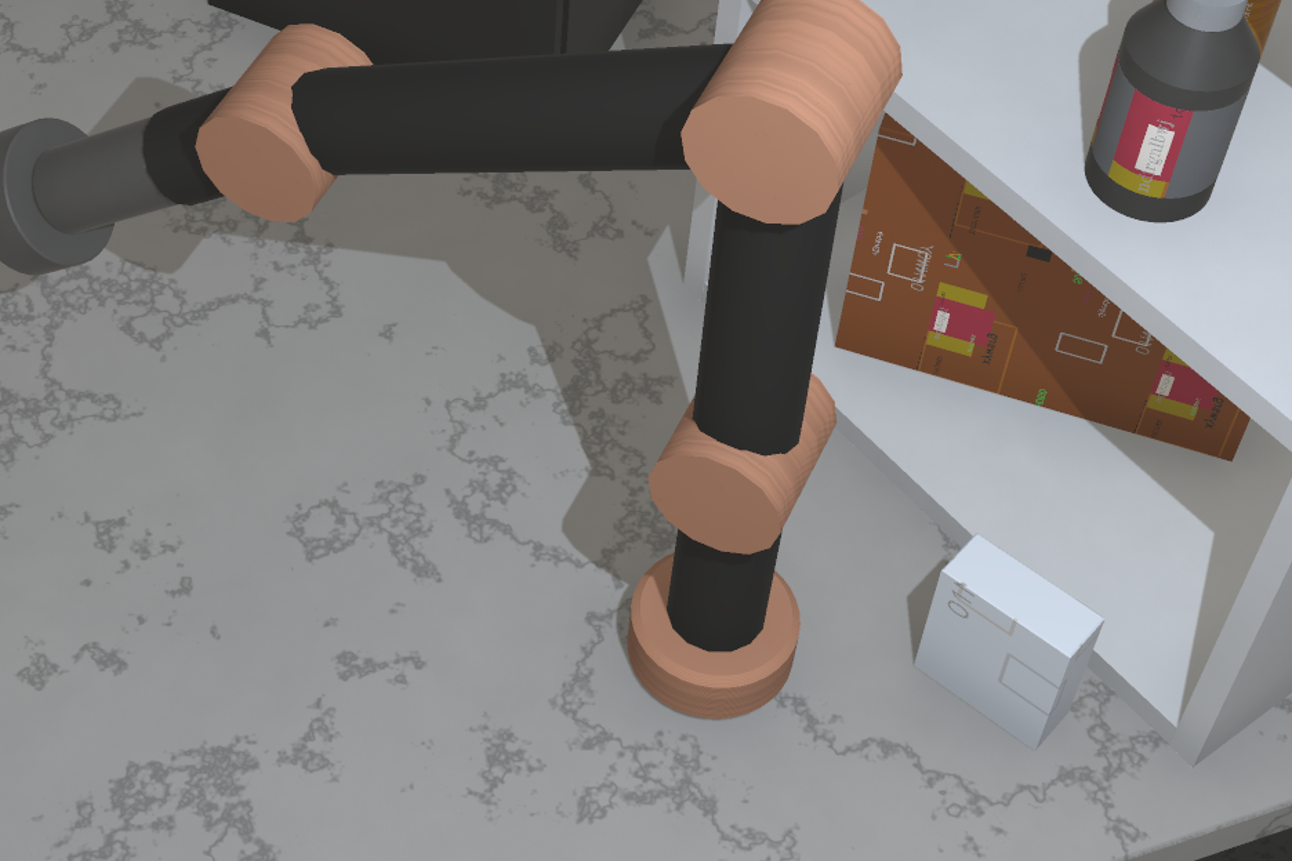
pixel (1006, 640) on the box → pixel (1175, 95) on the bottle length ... 0.265 metres
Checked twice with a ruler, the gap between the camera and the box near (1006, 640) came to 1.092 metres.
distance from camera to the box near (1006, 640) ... 1.092 metres
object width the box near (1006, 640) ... 0.074 metres
